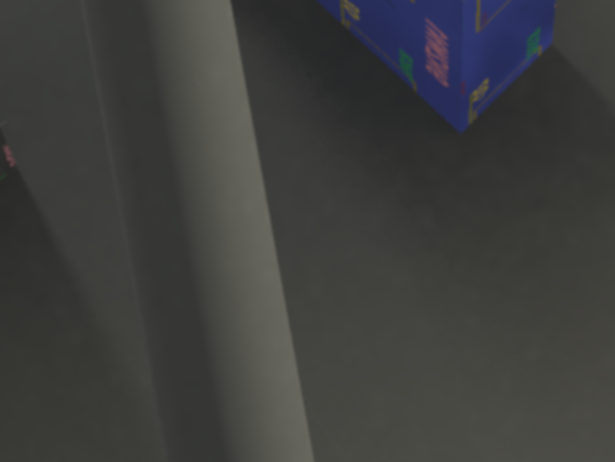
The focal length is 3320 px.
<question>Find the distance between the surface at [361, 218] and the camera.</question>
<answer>144.1cm.</answer>
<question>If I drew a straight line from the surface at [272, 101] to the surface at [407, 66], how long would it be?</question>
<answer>6.5cm.</answer>
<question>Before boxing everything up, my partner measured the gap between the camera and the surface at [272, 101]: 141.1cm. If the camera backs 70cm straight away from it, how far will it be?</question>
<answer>211.1cm.</answer>
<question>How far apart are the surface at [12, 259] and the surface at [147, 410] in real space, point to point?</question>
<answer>8.7cm.</answer>
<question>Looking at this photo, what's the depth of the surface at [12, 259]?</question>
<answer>139.7cm.</answer>
